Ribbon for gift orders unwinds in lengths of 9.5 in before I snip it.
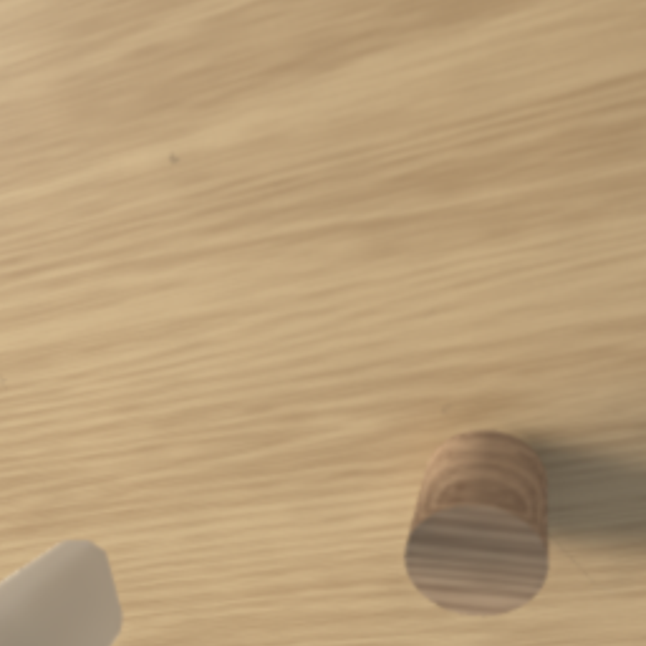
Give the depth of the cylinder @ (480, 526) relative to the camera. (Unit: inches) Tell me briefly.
Roughly 4.3 in from the viewpoint.

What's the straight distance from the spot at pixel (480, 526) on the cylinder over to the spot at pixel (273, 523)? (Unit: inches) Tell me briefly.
I'd say 2.3 in.

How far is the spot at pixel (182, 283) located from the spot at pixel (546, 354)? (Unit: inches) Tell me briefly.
About 2.7 in apart.

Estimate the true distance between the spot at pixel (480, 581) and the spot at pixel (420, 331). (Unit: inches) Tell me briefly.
About 1.9 in.

